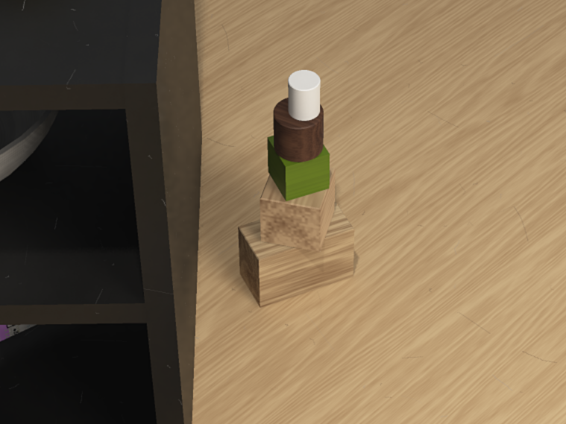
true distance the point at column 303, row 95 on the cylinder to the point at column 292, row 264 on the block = 5 inches
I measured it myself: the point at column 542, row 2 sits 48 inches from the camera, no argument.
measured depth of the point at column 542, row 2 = 48 inches
